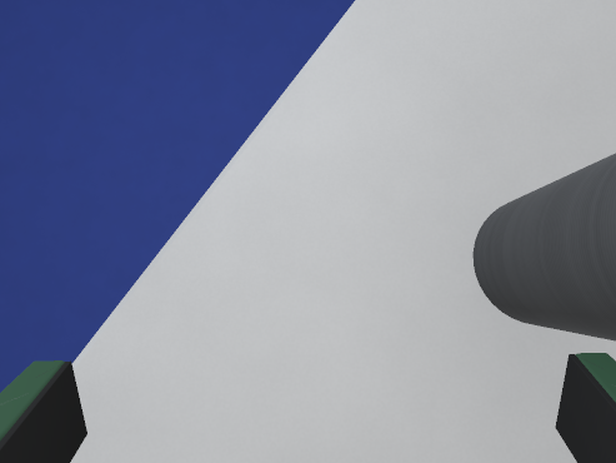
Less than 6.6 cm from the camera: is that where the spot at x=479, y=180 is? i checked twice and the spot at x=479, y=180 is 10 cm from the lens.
No
